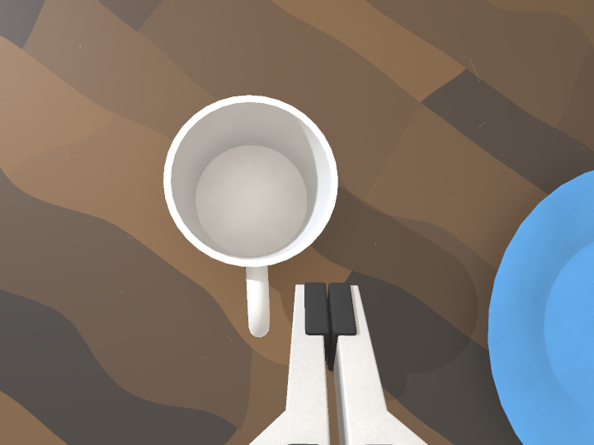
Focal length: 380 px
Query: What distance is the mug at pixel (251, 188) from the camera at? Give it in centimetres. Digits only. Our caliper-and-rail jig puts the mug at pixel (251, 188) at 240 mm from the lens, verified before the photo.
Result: 24
